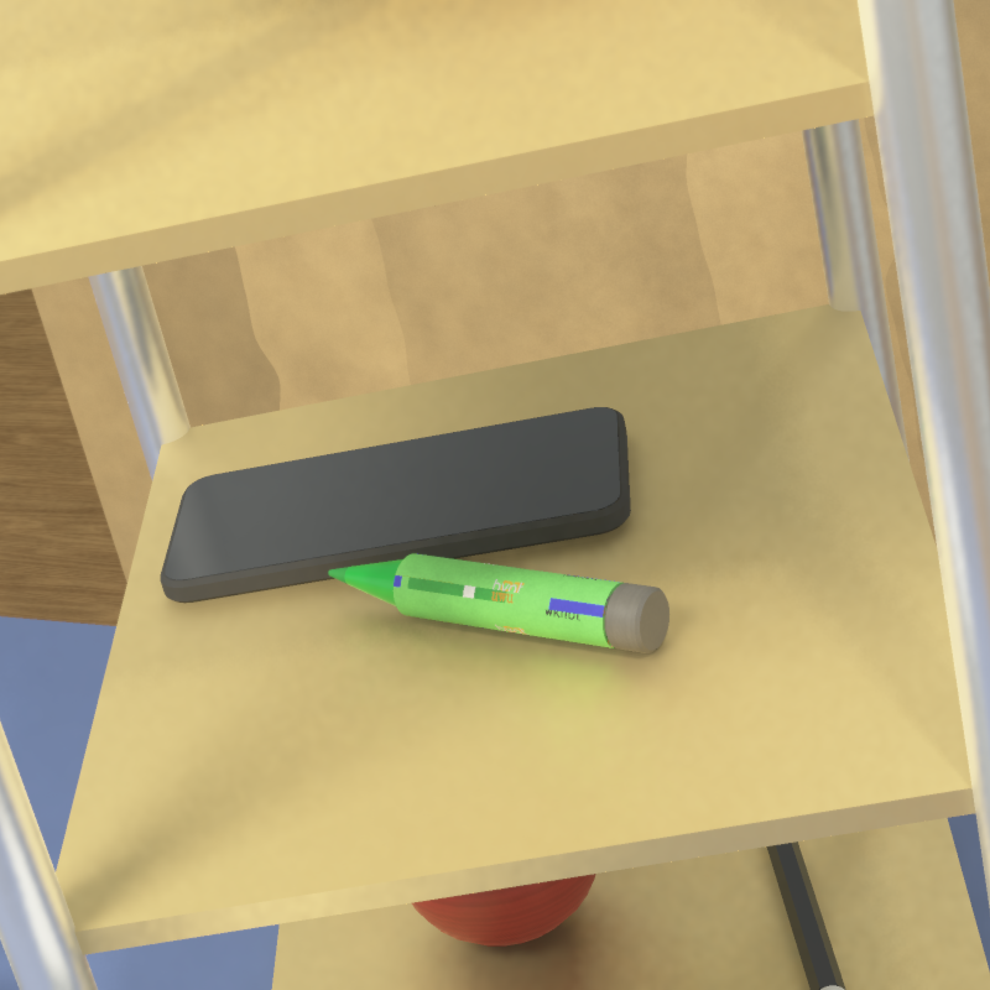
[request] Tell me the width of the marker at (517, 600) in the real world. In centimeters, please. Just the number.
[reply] 1.8
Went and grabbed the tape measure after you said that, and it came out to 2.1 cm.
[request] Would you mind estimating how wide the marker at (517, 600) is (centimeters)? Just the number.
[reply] 2.1
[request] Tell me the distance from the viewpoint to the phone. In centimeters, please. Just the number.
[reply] 90.7
